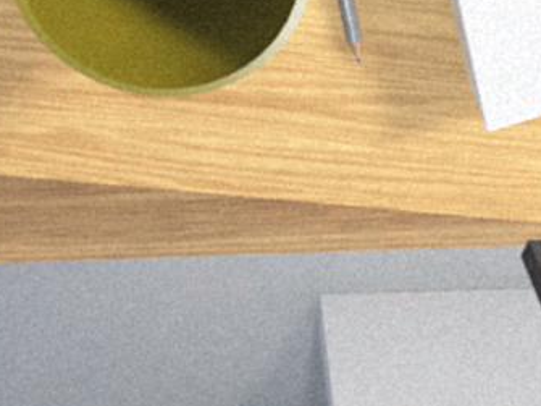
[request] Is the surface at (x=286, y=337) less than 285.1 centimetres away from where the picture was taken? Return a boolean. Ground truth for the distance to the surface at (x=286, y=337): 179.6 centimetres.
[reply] true
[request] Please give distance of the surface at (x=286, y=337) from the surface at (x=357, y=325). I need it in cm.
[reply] 25.7
